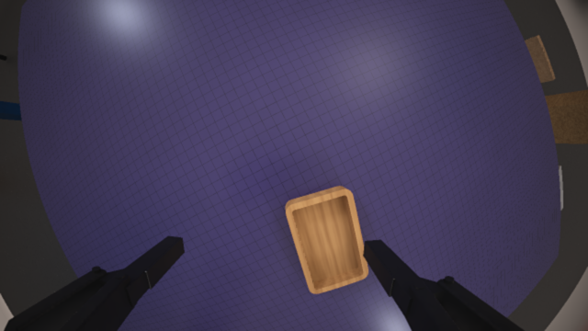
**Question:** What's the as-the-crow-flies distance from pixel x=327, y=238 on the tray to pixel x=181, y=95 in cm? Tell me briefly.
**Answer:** Close to 21.2 centimeters.

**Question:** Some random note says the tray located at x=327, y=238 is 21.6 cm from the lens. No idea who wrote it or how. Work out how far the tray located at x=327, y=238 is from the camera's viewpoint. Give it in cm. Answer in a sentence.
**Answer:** It's about 23.7 centimeters away.

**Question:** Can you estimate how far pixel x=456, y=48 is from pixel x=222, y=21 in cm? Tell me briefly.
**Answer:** approx 29 centimeters

